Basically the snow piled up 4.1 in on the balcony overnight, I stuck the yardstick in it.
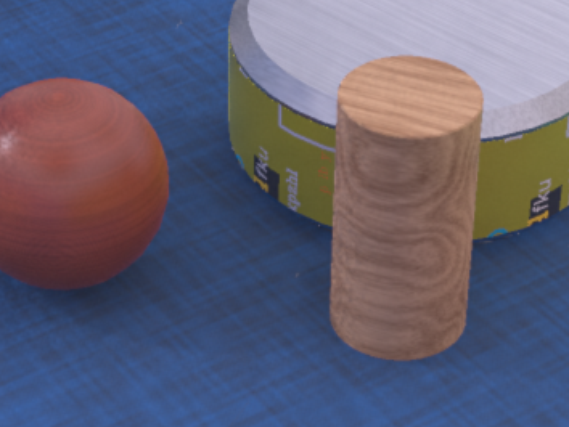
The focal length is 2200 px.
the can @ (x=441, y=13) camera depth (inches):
18.7
